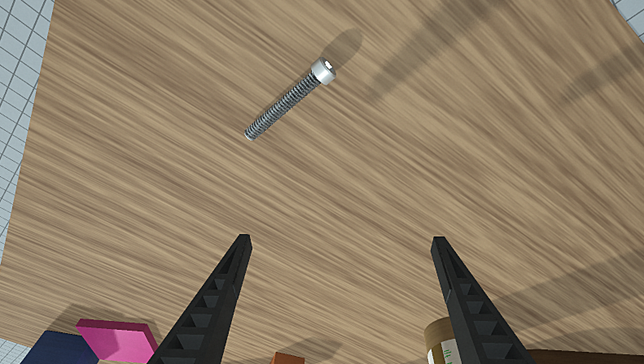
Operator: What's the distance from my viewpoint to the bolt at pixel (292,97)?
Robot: 12.7 centimetres
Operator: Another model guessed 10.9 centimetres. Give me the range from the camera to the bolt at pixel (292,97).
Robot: 12.7 centimetres
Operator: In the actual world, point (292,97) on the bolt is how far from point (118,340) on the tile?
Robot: 24.2 centimetres
